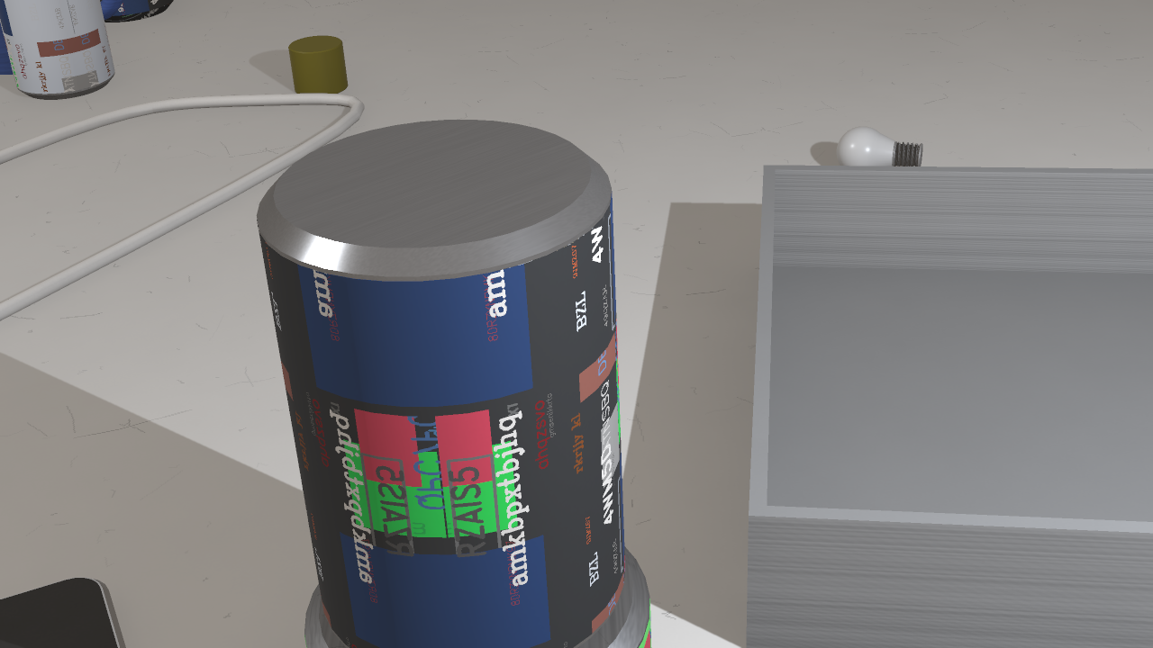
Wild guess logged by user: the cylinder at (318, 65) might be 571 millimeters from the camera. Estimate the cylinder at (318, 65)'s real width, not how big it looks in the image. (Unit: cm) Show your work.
Distance from the camera ≈ 76.0 cm
Edge pixels: (292, 69), (344, 62)
Apparent span = √((344 − 292)² + (69 − 62)²) = 52 px
Focal length ≈ 1430 px
Physical span = distance from the camera × apparent span / focal length = 76.0 × 52 / 1430 = 2.8 cm
